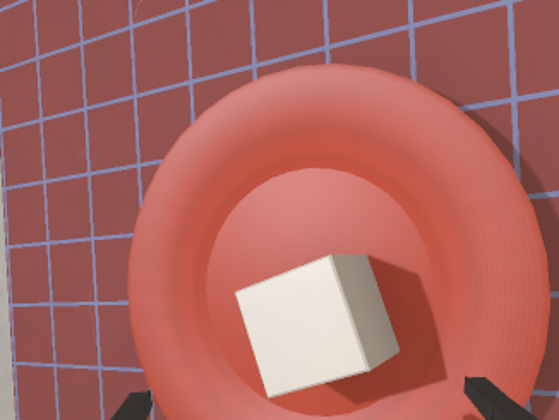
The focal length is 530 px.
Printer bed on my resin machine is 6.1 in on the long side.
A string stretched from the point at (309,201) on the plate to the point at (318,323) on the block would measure 3.2 in.
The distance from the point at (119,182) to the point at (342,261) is 7.2 in.
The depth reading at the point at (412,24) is 10.6 in.
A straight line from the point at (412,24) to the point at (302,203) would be 4 in long.
